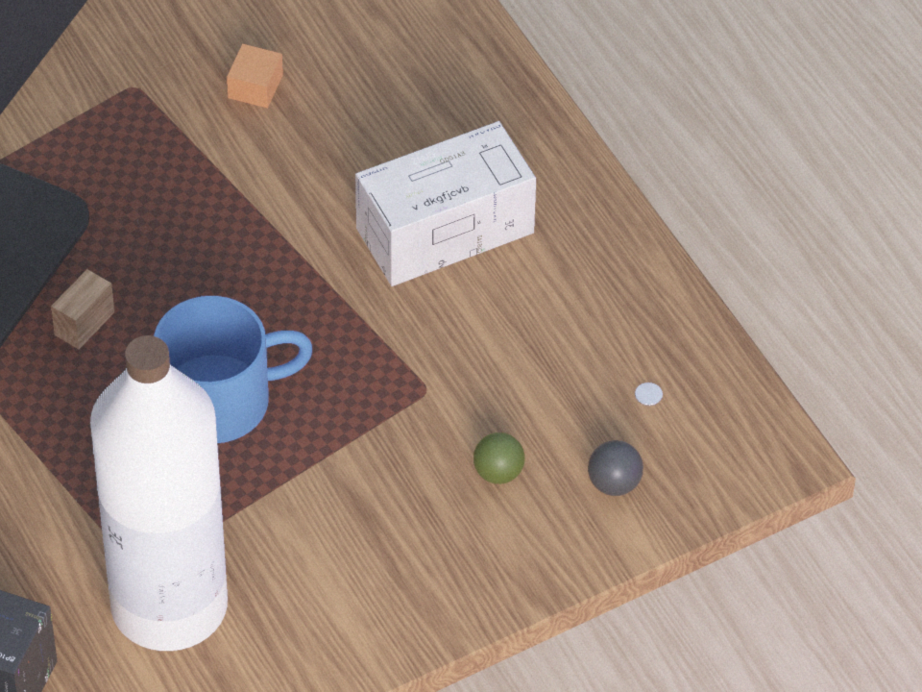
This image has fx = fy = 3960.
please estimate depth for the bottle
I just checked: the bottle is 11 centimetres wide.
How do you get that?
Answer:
Actual size = 11.0 cm (given)
Endpoints: (99, 499), (219, 486)
Size in the image = sqrt((219 - 99)^2 + (499 - 486)^2) = 121 px
Depth = focal length * actual size / size in the image = 3960 * 11.0 / 121 = 360.0 cm
